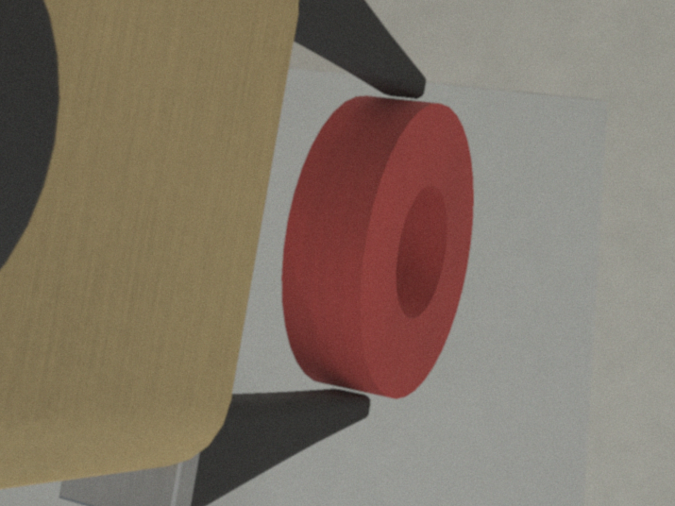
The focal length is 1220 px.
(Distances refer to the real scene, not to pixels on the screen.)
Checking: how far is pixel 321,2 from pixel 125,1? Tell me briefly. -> That's roughly 81 mm.
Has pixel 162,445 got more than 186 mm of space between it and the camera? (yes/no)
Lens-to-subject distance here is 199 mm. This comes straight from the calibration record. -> Yes
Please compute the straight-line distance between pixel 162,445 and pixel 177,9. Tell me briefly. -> It comes to 70 mm.
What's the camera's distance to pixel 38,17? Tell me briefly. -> The depth is 143 mm.
